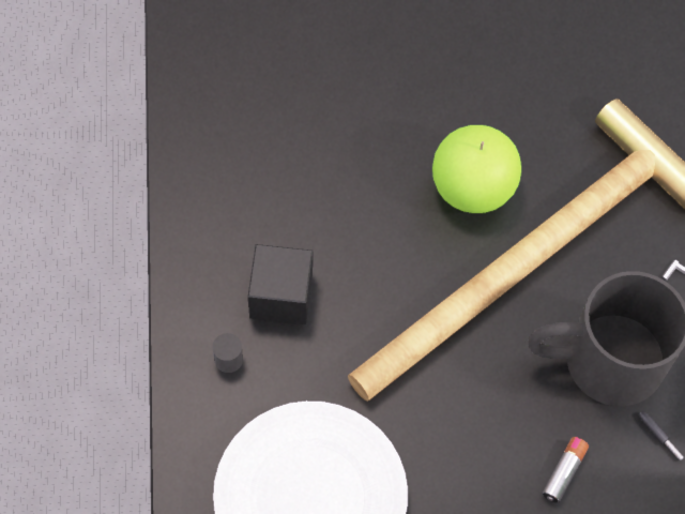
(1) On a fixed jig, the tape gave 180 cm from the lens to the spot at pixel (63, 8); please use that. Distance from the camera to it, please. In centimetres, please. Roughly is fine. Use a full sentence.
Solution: The camera sees the spot at pixel (63, 8) at a depth of 180 cm.
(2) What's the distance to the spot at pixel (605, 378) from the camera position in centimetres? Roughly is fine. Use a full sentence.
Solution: Along the camera's viewing axis, the spot at pixel (605, 378) is 92 cm out.
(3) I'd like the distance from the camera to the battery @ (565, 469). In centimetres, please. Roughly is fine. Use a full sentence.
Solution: In camera coordinates, the battery @ (565, 469) has a depth of 92 cm.
